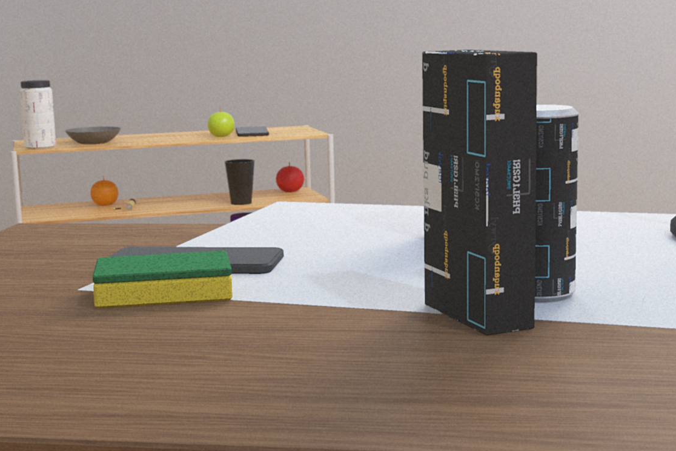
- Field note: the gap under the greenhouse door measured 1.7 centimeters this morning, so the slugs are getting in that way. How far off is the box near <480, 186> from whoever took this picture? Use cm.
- Roughly 68.8 centimetres.
